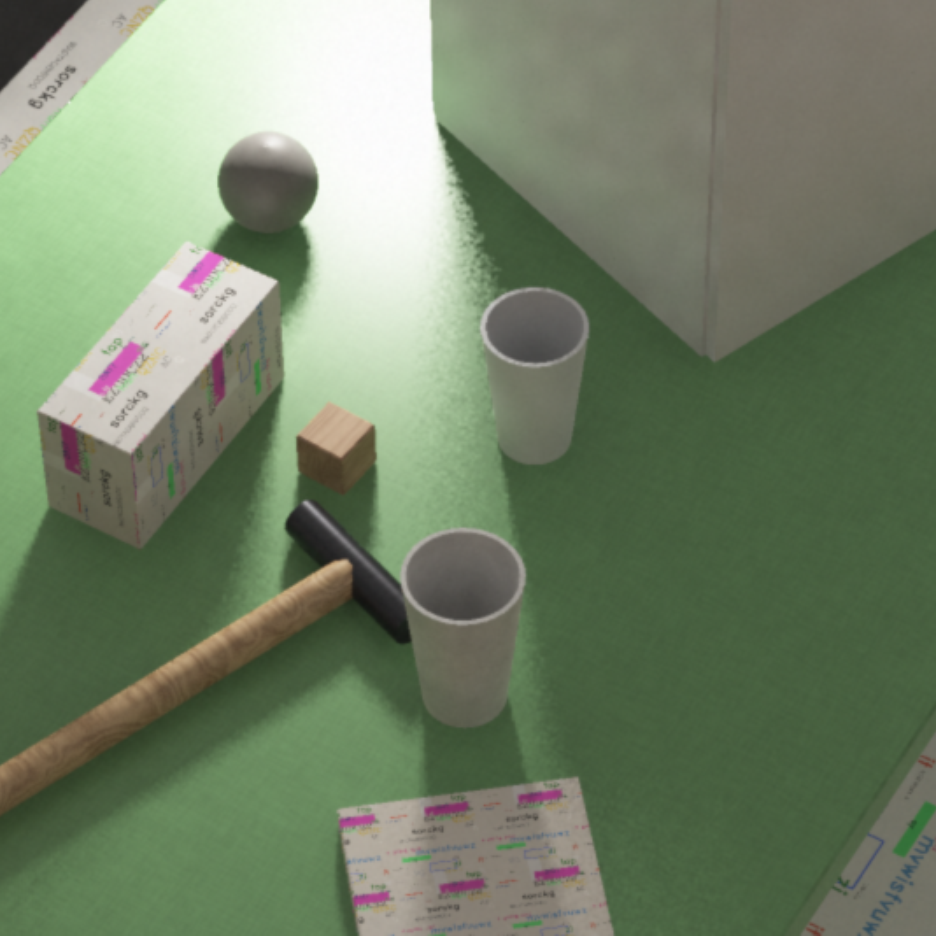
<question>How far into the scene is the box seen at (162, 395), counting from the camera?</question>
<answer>roughly 8.7 ft</answer>
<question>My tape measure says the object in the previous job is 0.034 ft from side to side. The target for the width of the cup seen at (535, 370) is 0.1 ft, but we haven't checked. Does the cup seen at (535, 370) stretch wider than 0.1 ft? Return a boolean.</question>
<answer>true</answer>
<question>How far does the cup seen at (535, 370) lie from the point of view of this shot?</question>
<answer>roughly 8.7 ft</answer>
